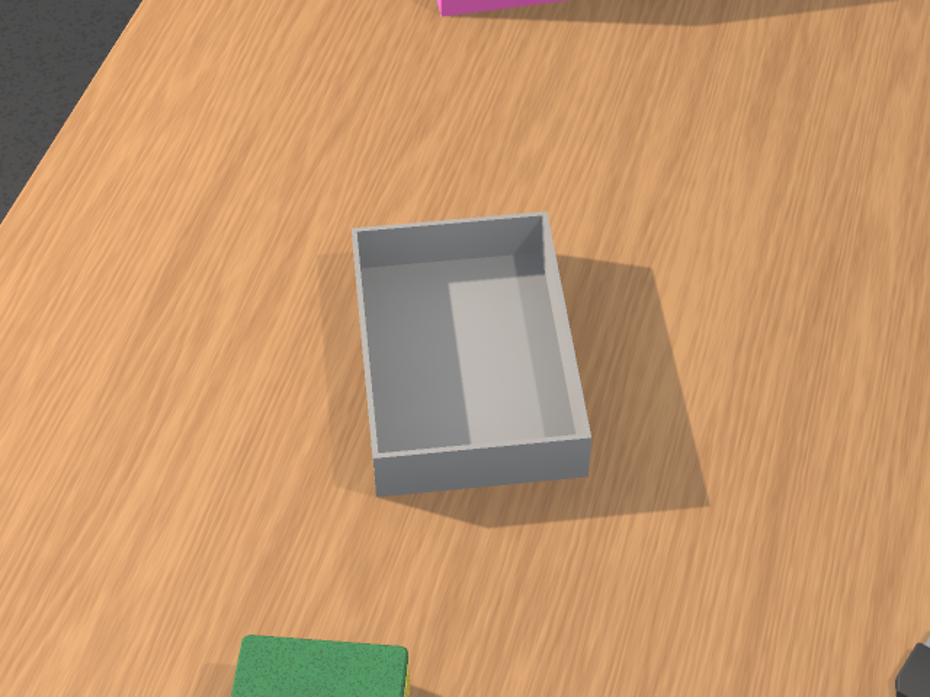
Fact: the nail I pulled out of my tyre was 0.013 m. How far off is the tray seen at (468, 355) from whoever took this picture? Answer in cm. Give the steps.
Actual size ≈ 9.8 cm
Edge pixels: (363, 362), (572, 343)
Size in pixels = √((572 − 363)² + (362 − 343)²) = 210 px
Focal length ≈ 1690 px
Depth = focal length × actual size / size in pixels = 1690 × 9.8 / 210 = 78.9 cm
